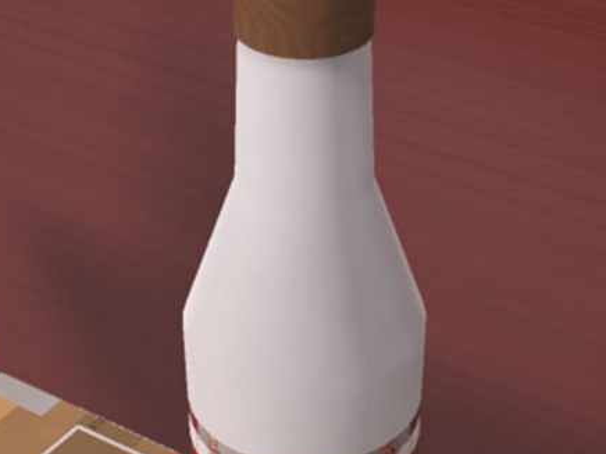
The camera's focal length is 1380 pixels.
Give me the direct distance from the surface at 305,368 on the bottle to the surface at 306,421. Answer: ~0.6 in
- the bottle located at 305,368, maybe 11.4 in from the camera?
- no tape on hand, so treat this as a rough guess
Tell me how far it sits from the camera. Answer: ~12.3 in
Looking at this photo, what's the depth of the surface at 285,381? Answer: ~12.4 in
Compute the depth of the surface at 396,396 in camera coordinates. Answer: ~12.9 in
